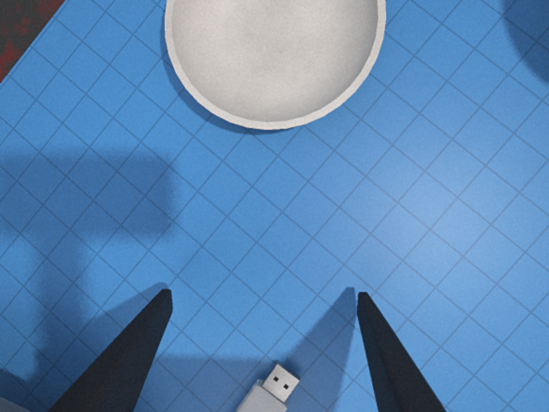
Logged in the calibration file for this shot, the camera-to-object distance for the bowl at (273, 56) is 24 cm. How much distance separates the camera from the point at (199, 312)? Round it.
Along the camera's viewing axis, the point at (199, 312) is 25 cm out.
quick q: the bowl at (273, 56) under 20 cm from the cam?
No.
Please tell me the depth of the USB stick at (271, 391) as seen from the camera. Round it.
The z-distance from the camera to the USB stick at (271, 391) is 23 cm.
